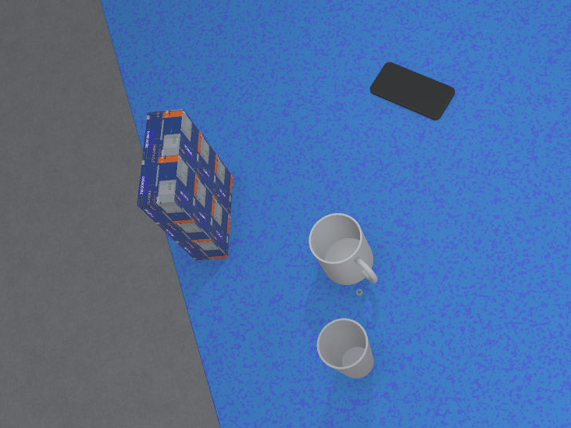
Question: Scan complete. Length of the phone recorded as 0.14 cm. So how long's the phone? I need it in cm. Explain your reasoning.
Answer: 0.14 cm can't be right, so I'll go by the picture.
Distance from the camera ≈ 146.0 cm
Edge pixels: (377, 75), (447, 105)
Size in the image = √((447 - 377)² + (105 - 75)²) = 76 px
Focal length ≈ 830 px
Physical size = distance from the camera · size in the image / focal length = 146.0 · 76 / 830 = 13.4 cm
